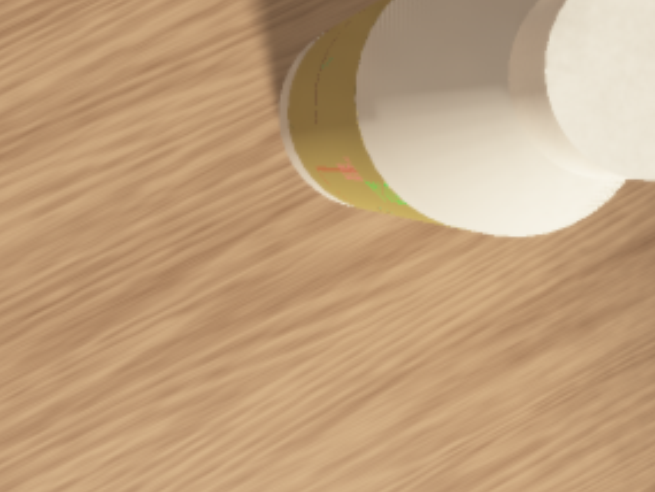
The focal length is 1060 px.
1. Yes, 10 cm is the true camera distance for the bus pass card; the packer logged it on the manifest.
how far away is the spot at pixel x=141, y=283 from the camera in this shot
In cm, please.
28 cm from the camera.
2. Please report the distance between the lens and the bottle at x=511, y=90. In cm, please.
Depth: 15 cm.
